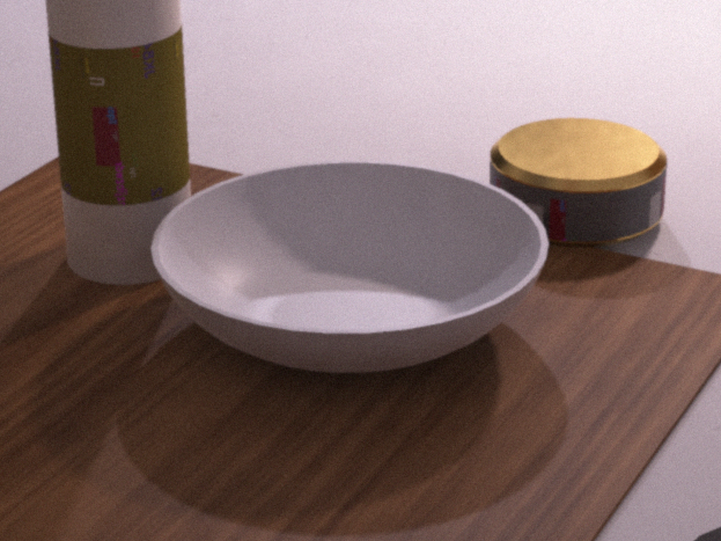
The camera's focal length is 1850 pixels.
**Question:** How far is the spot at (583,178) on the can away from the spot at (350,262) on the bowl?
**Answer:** The distance is about 116mm.

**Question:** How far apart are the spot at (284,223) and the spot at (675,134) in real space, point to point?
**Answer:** It comes to 260mm.

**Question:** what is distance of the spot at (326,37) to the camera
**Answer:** Looks like 1159mm.

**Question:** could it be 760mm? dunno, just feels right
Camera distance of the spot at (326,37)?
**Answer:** 1159mm from the camera.

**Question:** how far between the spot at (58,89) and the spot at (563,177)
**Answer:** Estimated: 237mm.

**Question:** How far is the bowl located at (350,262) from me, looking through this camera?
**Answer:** Close to 857mm.

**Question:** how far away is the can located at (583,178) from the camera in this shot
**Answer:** Its depth is about 867mm.

